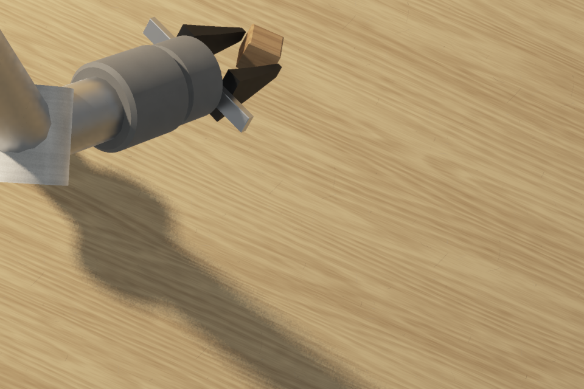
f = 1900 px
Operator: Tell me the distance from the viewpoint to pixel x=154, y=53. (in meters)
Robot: ~1.32 m
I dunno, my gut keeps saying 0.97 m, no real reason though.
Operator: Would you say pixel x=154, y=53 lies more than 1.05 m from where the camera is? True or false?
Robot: true
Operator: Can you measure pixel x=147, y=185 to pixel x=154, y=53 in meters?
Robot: ~0.44 m
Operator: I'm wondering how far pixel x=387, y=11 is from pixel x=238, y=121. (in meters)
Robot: ~0.43 m
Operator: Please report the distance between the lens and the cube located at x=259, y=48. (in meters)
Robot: ~1.41 m
